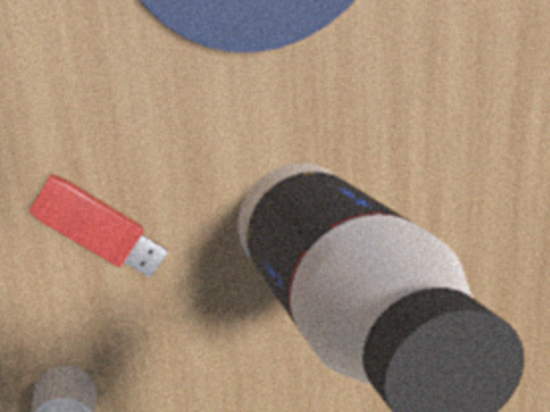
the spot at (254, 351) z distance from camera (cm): 27.4
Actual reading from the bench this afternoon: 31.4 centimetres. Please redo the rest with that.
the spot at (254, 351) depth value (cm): 31.4
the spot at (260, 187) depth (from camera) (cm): 28.7
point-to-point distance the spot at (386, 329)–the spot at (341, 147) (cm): 13.6
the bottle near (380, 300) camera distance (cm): 18.6
